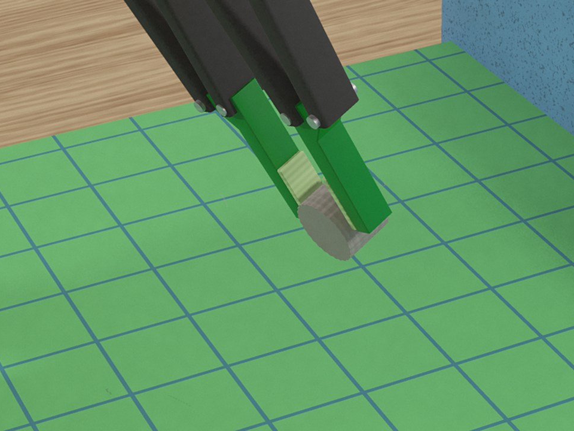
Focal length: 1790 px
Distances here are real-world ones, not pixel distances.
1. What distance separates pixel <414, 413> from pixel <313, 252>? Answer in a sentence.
That's roughly 13.7 cm.
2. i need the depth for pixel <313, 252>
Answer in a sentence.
It's roughly 87.8 cm from the lens.
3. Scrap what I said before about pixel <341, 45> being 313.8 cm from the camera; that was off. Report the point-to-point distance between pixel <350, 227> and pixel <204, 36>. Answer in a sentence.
The distance is about 7.8 cm.
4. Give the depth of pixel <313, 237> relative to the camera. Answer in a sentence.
It's roughly 60.6 cm from the lens.
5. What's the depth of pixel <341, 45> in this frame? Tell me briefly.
Estimated at 295.1 cm.
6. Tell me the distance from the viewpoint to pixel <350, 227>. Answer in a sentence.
The camera is 58.7 cm from pixel <350, 227>.
